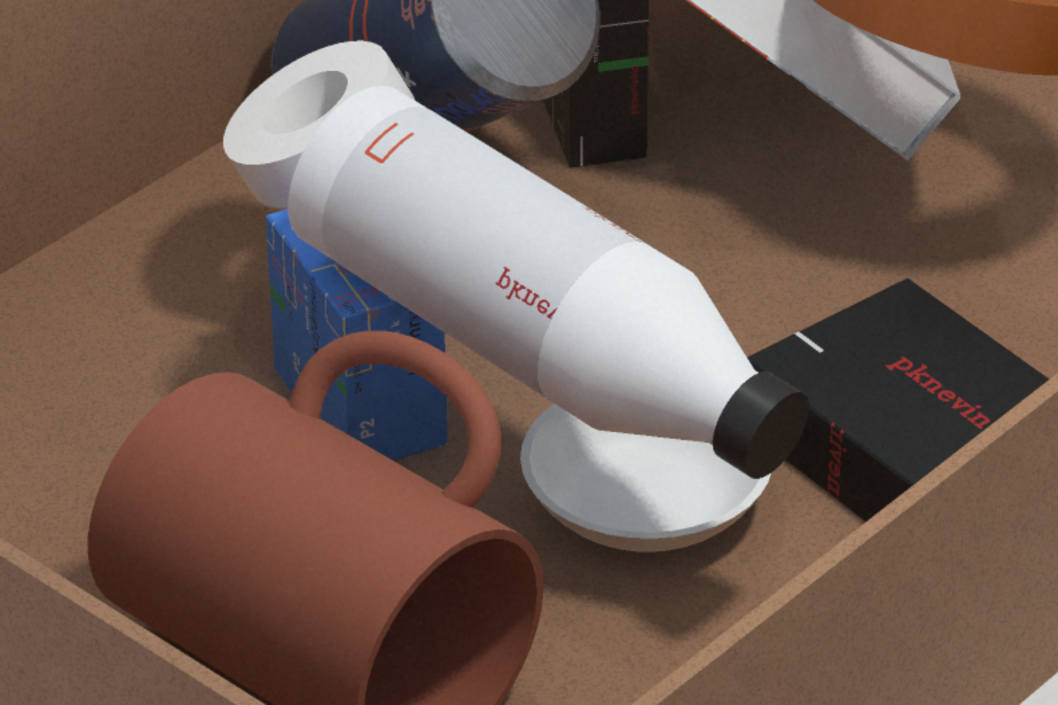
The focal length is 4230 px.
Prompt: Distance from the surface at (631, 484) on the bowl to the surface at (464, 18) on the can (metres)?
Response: 0.17 metres

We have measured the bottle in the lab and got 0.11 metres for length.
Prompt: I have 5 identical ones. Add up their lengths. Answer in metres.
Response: 0.55 metres

